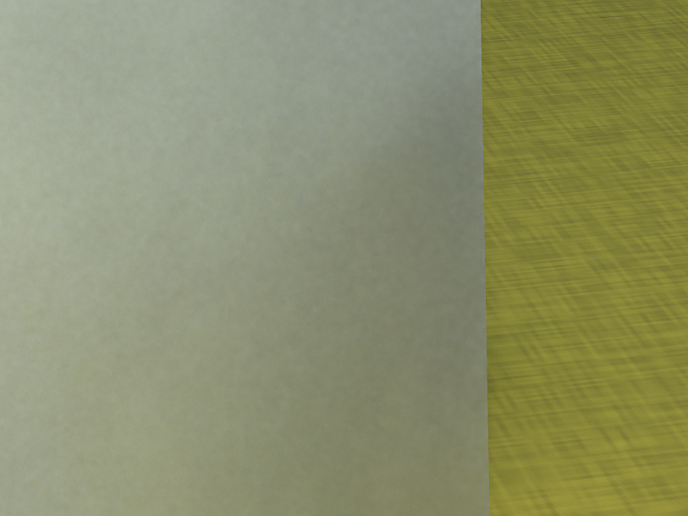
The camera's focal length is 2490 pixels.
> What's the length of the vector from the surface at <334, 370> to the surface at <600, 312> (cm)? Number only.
28
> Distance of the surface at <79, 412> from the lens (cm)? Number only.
66
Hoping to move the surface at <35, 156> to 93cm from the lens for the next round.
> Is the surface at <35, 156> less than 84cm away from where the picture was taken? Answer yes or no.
yes
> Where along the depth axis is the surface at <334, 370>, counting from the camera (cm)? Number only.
75
